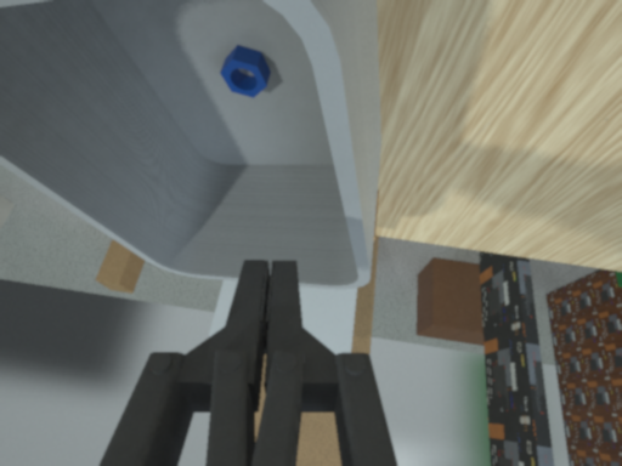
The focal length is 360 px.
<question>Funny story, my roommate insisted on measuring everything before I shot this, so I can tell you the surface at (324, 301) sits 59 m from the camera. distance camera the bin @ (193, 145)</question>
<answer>9.4 inches</answer>
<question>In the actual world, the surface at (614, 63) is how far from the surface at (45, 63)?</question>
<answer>8.9 inches</answer>
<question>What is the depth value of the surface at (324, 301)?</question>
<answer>I think there's been a mix-up: it looks like 58.7 inches, not 59 m.</answer>
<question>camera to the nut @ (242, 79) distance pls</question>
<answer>7 inches</answer>
